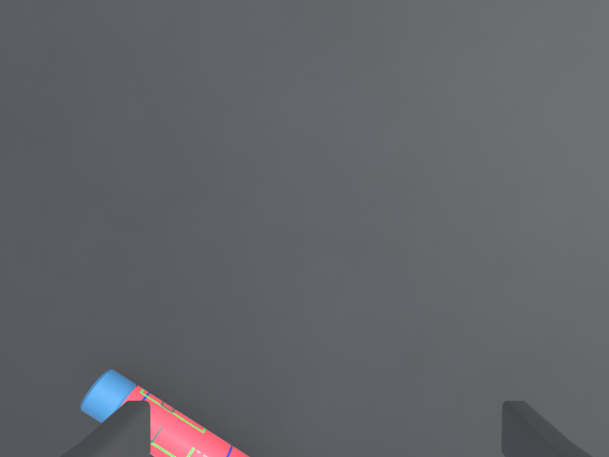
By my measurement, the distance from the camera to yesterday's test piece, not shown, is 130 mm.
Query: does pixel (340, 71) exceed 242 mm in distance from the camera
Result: no
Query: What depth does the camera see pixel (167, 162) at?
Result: Somewhere near 174 mm.
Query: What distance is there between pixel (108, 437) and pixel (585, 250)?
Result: I get 157 mm.
